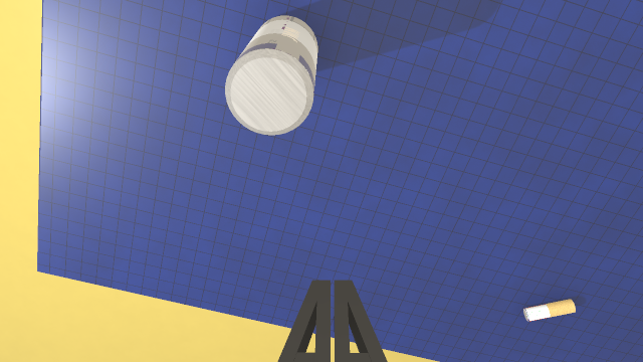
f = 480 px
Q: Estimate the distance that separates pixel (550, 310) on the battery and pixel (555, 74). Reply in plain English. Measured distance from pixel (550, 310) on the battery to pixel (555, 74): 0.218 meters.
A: I'll go with the given 0.218 meters.
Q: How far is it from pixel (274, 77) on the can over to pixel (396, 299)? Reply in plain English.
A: It comes to 0.281 meters.
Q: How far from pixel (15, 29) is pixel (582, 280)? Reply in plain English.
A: Straight line: 1.201 meters.
